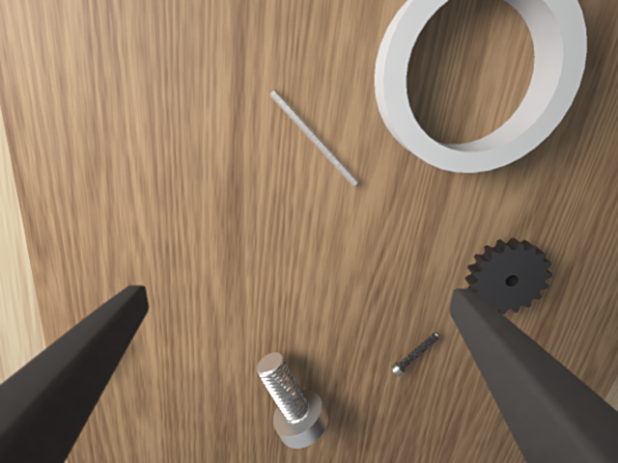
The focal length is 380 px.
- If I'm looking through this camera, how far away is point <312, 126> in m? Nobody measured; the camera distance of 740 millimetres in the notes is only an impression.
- Looks like 0.216 m.
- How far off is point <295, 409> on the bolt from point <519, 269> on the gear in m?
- Around 0.175 m.
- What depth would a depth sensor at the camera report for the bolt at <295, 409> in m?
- 0.261 m or so.
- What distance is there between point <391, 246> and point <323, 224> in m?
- It's about 0.047 m.
